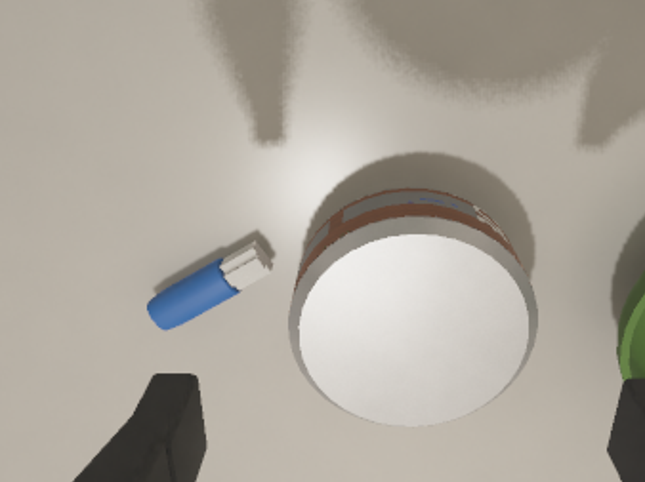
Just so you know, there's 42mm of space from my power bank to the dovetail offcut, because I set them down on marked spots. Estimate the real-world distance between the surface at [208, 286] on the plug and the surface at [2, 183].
82mm

